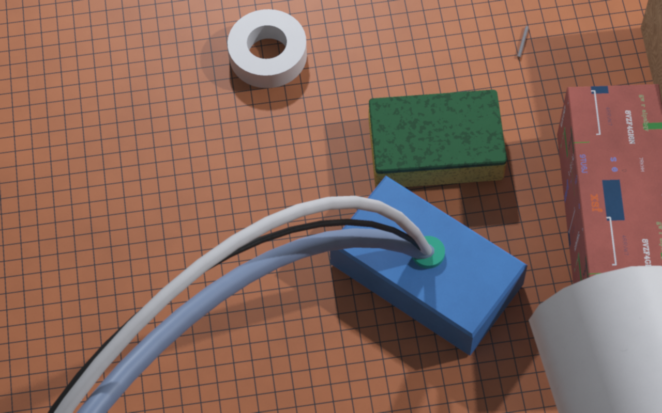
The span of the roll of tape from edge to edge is 6.1 centimetres.
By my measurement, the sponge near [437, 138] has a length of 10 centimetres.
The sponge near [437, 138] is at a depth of 120.6 centimetres.
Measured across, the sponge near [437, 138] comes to 7 centimetres.
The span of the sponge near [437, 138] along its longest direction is 10 centimetres.
